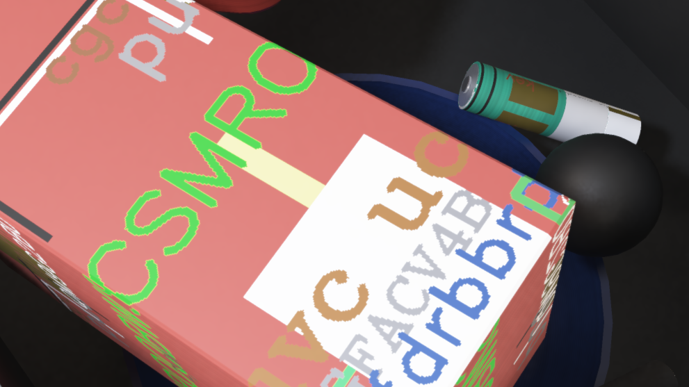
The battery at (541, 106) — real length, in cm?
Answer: ~6.8 centimetres
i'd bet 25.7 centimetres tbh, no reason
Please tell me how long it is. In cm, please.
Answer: ~6.8 centimetres
